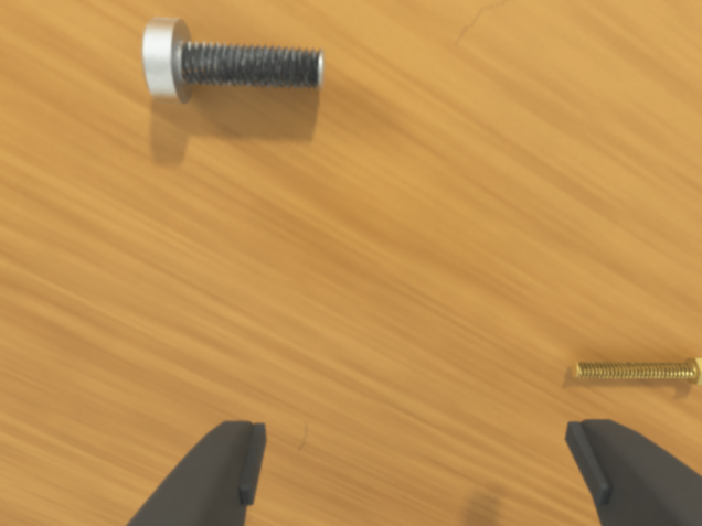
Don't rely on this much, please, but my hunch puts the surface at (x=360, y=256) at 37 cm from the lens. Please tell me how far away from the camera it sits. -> 12.8 cm
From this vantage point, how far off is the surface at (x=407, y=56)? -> 11.1 cm
